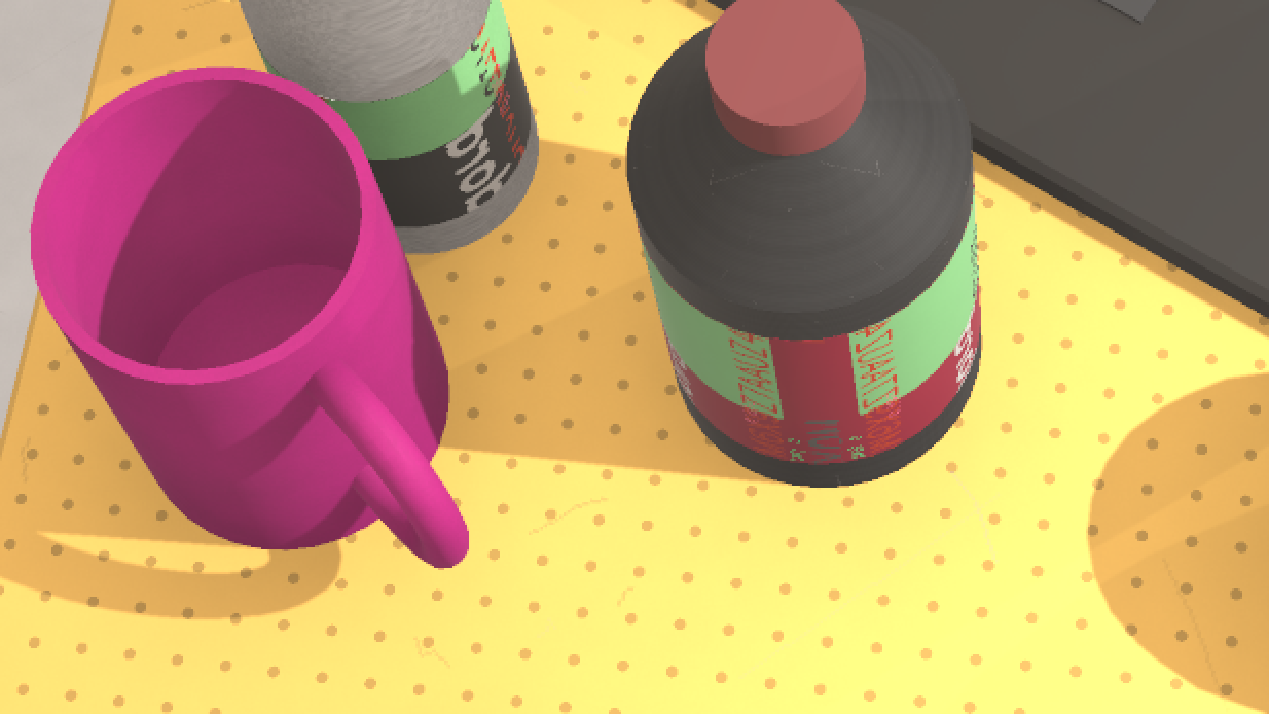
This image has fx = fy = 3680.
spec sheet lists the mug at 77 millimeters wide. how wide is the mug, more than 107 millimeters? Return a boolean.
false
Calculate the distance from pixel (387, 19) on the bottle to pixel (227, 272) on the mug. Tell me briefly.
I get 121 millimeters.
